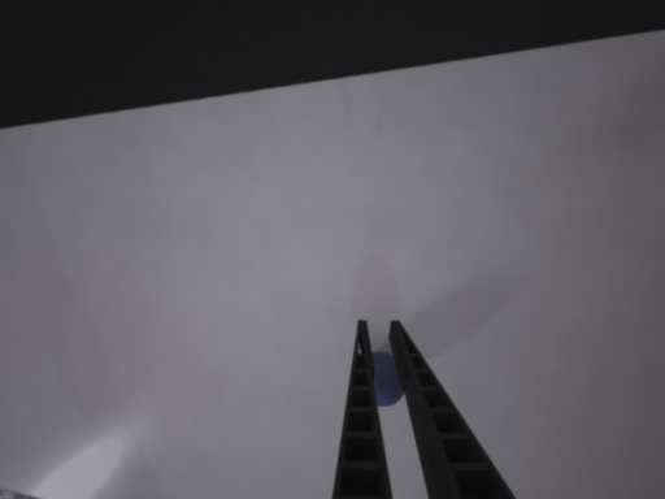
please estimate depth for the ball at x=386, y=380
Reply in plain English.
It's roughly 7.5 inches from the lens.

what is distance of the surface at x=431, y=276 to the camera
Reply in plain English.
The camera is 8.4 inches from the surface at x=431, y=276.

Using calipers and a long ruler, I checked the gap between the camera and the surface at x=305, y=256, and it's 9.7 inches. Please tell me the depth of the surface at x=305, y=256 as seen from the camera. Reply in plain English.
9.7 inches, going by the figure you gave.

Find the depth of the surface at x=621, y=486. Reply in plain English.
The camera is 9 inches from the surface at x=621, y=486.

